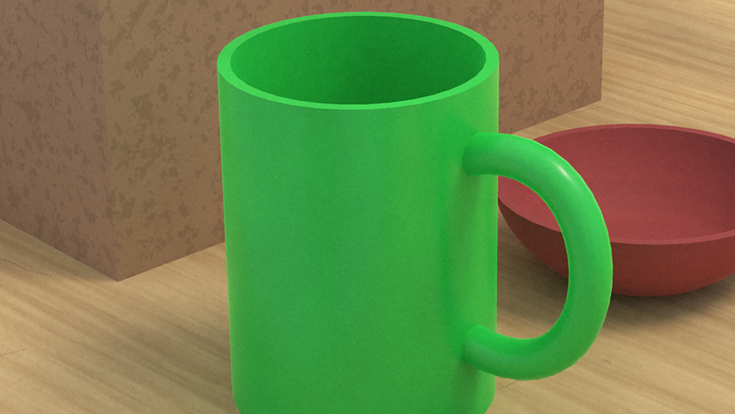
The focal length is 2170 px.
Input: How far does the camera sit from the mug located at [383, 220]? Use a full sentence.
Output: The depth at the mug located at [383, 220] is 0.5 m.
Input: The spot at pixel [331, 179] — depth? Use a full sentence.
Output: The distance between the lens and the spot at pixel [331, 179] is 0.49 m.
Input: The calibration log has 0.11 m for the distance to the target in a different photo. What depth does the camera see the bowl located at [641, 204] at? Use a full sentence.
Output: The distance between the lens and the bowl located at [641, 204] is 0.63 m.
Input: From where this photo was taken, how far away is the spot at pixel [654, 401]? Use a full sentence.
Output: The distance from the camera to the spot at pixel [654, 401] is 0.54 m.
